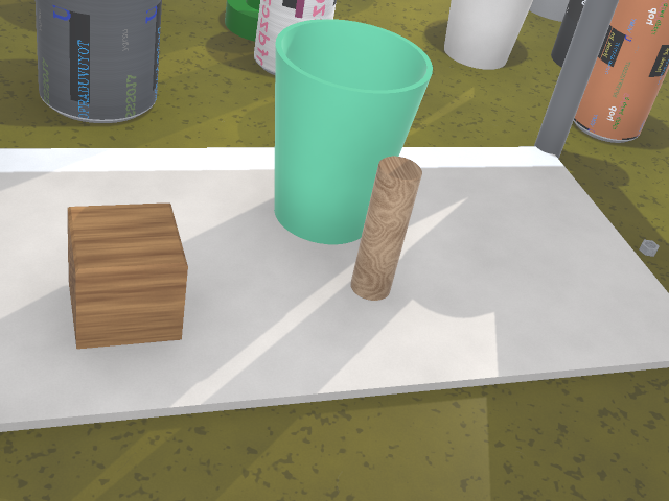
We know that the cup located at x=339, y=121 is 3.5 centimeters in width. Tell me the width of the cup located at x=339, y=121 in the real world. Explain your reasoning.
Actual span ~ 3.5 cm (your figure)
No estimate is needed, so the answer is 3.5 cm.
